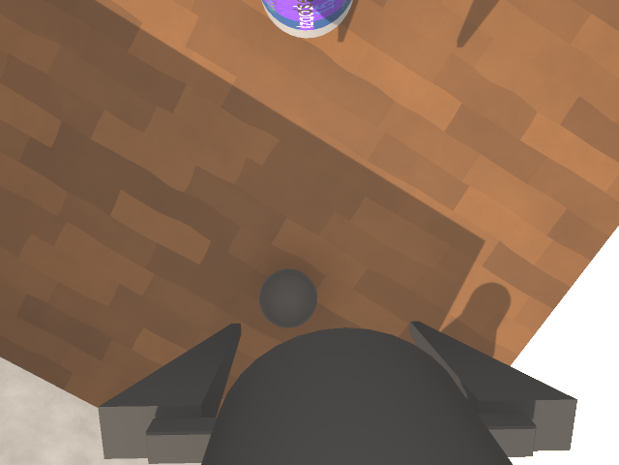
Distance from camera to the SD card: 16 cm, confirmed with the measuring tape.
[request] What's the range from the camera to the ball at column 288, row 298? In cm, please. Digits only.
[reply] 25
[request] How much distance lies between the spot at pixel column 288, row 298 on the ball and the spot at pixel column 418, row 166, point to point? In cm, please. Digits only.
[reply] 14
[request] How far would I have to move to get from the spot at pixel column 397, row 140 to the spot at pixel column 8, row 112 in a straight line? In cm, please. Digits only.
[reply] 29
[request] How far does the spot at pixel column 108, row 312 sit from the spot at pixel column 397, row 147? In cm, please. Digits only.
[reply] 26
